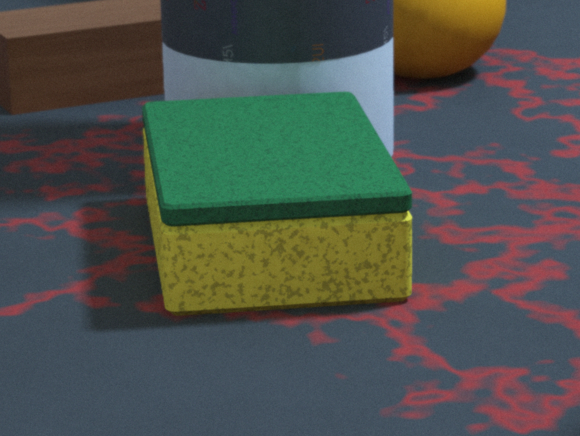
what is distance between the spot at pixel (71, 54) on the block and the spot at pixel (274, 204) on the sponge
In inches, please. 8.6
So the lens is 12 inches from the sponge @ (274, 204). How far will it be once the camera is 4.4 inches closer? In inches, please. 7.6
